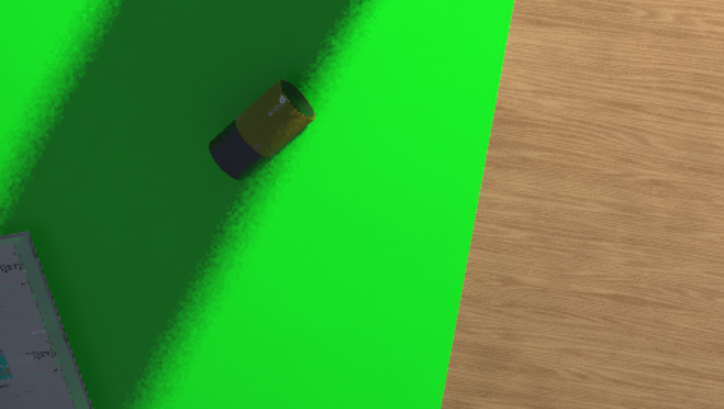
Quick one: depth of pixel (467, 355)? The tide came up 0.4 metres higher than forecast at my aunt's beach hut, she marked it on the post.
1.137 metres
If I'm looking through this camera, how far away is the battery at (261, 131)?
0.379 metres
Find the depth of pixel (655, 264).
1.057 metres
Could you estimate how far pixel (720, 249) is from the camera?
1.039 metres
